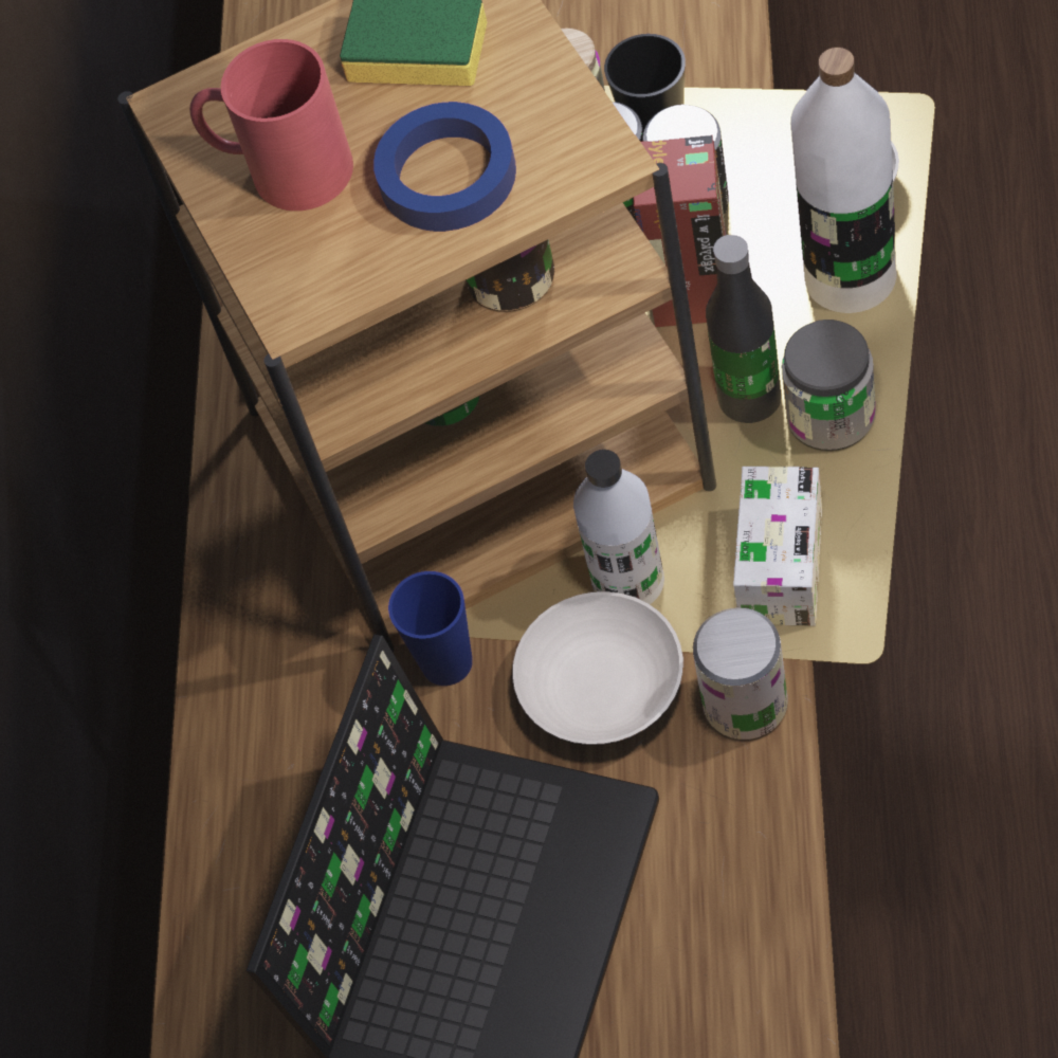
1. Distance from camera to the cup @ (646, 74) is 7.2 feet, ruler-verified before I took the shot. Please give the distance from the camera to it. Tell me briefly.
Relative to the camera, the cup @ (646, 74) sits at a depth of 7.2 feet.
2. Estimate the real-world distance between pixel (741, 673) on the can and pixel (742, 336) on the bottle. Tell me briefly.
Between pixel (741, 673) on the can and pixel (742, 336) on the bottle, the distance is 0.9 feet.
